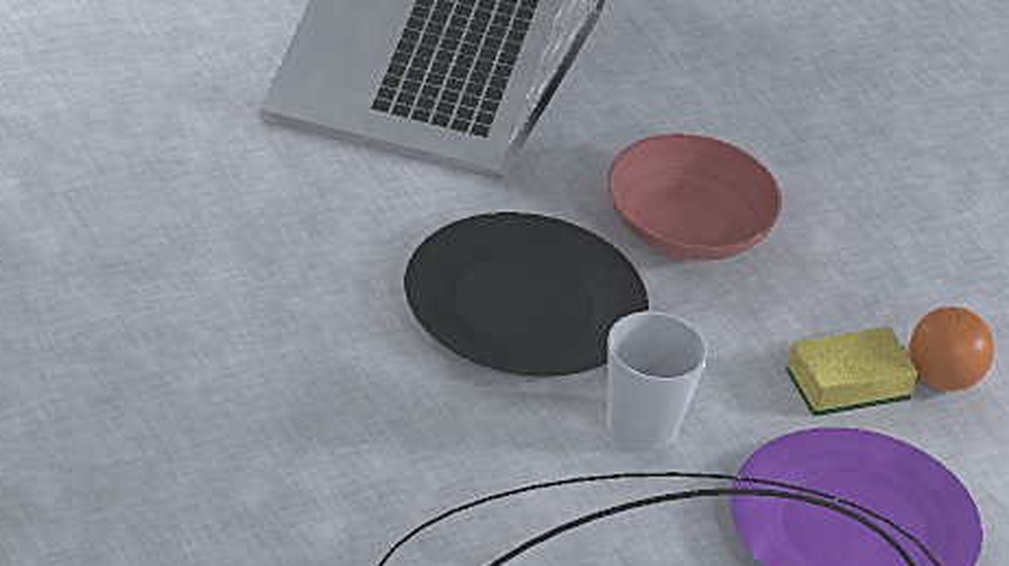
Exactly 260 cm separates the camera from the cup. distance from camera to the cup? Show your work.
Distance = 260.0 cm, as given
There's nothing to calculate: the depth is 260.0 cm.
